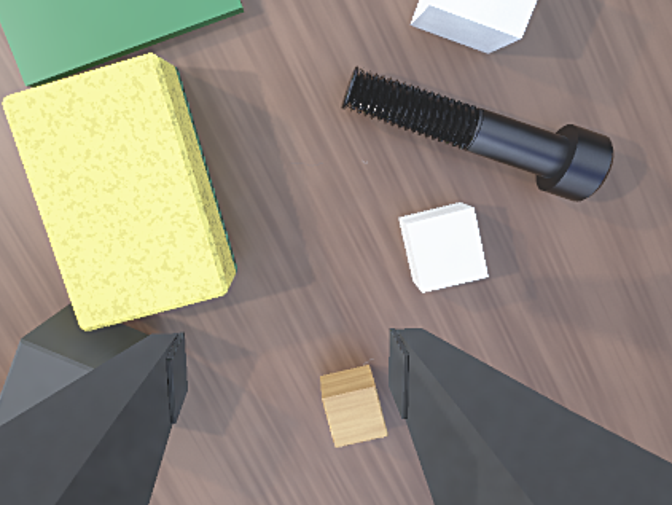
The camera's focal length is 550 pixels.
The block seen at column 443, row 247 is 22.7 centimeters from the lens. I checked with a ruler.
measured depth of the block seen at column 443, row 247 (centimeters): 22.7
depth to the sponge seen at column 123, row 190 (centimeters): 19.7
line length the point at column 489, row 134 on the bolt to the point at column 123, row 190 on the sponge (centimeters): 14.1
